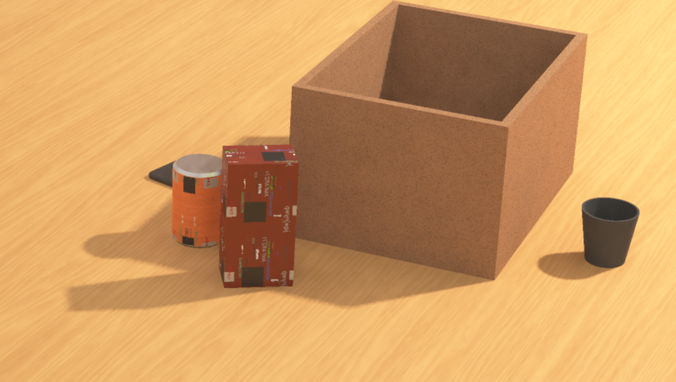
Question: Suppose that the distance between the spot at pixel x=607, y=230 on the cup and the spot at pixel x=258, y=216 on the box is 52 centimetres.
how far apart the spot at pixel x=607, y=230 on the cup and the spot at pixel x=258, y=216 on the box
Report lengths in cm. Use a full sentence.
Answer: The 3D distance between the spot at pixel x=607, y=230 on the cup and the spot at pixel x=258, y=216 on the box comes to 52 centimetres.

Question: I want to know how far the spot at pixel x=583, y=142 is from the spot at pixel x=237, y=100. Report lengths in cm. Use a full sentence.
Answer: Measured point to point, the spot at pixel x=583, y=142 and the spot at pixel x=237, y=100 are 60 centimetres apart.

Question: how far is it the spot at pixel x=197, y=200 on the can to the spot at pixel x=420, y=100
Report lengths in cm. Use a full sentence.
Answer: Between the spot at pixel x=197, y=200 on the can and the spot at pixel x=420, y=100, the distance is 55 centimetres.

